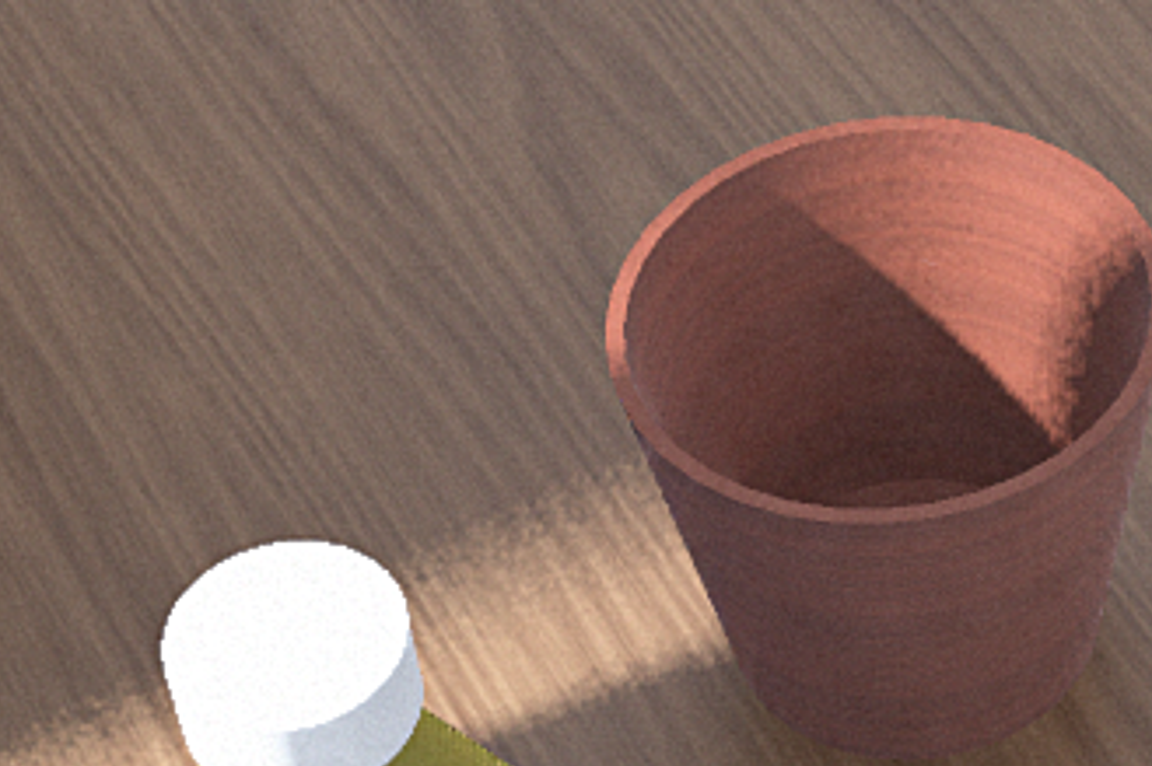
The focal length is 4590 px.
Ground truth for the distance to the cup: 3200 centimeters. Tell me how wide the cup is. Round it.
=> 9 centimeters.
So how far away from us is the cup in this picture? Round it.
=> That 3200 centimeters doesn't fit this picture. I'd estimate 81 centimeters.
